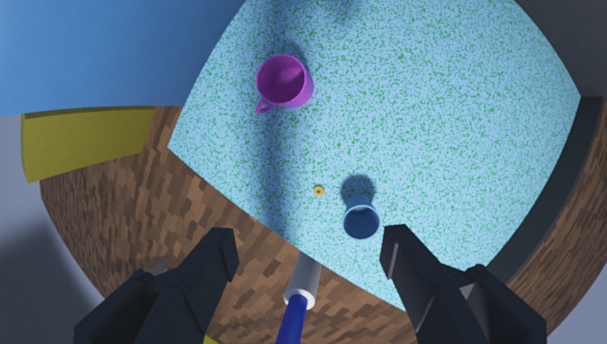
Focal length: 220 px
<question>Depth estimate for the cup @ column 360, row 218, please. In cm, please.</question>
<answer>47 centimetres</answer>
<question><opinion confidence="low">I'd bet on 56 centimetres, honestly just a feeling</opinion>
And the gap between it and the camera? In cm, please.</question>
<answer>47 centimetres</answer>
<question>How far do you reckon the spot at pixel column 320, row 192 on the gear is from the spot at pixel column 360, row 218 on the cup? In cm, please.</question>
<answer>11 centimetres</answer>
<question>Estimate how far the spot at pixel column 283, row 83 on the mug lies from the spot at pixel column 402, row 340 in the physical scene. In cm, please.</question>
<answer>205 centimetres</answer>
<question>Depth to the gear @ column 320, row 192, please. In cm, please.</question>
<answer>48 centimetres</answer>
